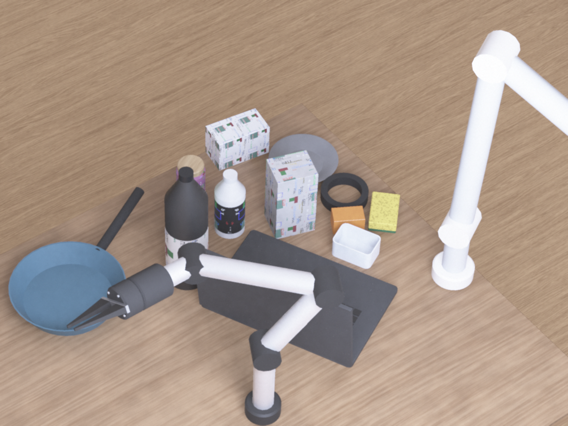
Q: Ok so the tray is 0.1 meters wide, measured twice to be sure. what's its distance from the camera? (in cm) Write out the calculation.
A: Actual size = 10.0 cm (given)
Edges: (333, 236), (378, 254)
Apparent size = √((378 - 333)² + (254 - 236)²) = 48 px
Focal length ≈ 1810 px
Depth = focal length · actual size / apparent size = 1810 · 10.0 / 48 = 377.1 cm
